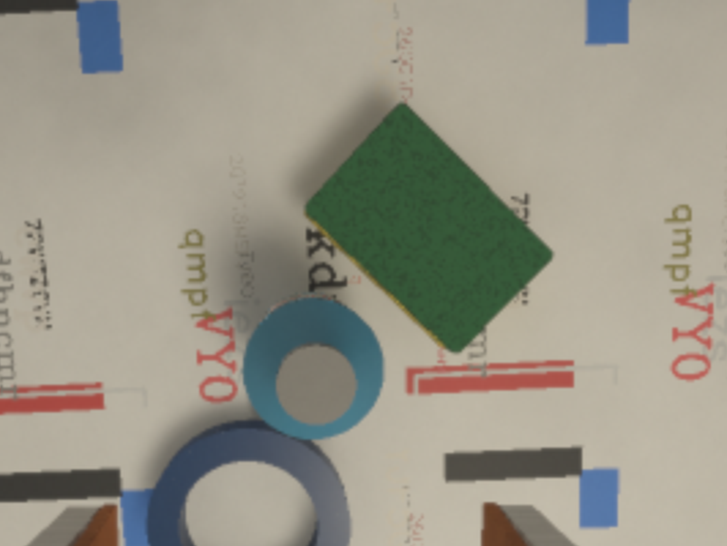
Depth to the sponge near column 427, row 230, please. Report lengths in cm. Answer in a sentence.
Measured from the camera, the sponge near column 427, row 230 is 36 cm away.

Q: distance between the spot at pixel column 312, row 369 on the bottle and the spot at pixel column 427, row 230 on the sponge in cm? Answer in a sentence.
A string stretched from the spot at pixel column 312, row 369 on the bottle to the spot at pixel column 427, row 230 on the sponge would measure 13 cm.

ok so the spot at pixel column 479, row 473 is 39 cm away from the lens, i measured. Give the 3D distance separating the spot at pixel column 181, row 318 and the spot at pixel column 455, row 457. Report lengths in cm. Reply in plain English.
Straight-line distance, the spot at pixel column 181, row 318 to the spot at pixel column 455, row 457: 17 cm.

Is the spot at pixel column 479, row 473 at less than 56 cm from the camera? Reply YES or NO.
YES

